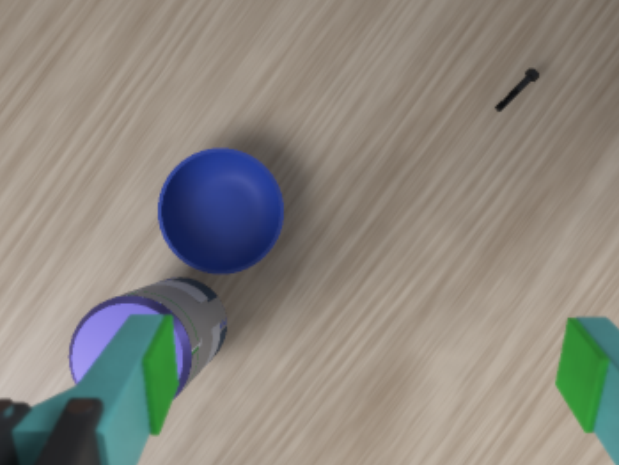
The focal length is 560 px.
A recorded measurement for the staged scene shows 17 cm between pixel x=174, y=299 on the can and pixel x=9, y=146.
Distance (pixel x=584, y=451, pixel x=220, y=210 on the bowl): 28.6 cm
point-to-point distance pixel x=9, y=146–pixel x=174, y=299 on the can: 17 cm
